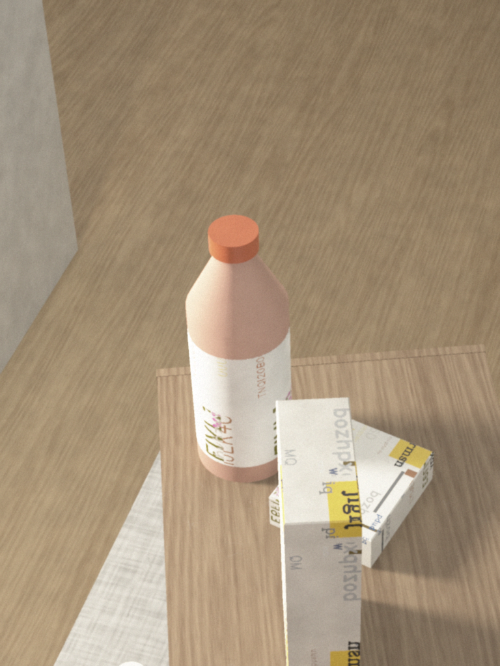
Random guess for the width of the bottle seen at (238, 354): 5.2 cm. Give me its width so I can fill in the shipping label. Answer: 6.3 cm
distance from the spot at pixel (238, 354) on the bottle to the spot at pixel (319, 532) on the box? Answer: 19.5 cm
